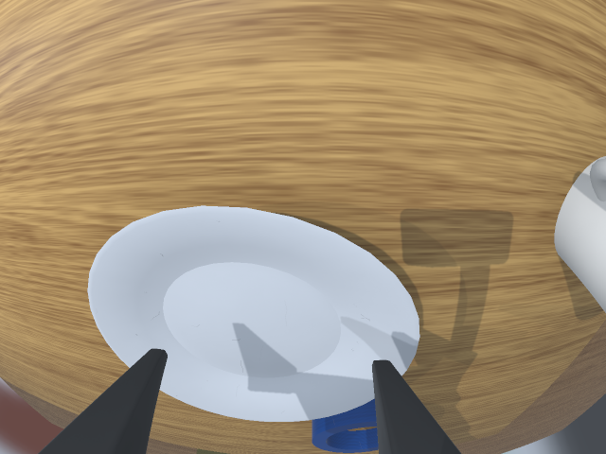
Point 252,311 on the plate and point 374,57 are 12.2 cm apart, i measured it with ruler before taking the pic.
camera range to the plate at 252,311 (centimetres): 14.3
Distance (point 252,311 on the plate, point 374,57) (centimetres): 12.2
